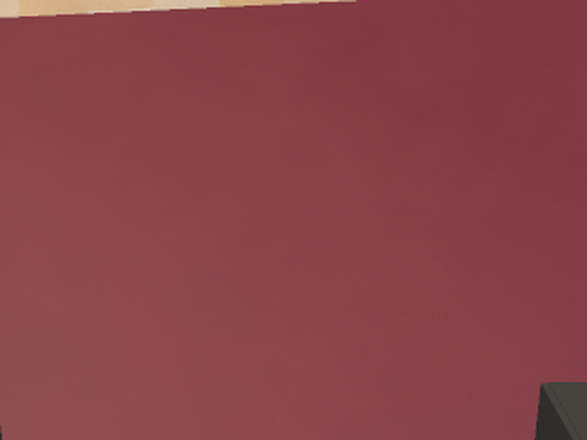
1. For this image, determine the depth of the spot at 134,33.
285 mm
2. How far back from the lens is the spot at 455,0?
304 mm
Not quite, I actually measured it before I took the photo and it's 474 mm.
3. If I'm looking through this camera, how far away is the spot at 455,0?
474 mm
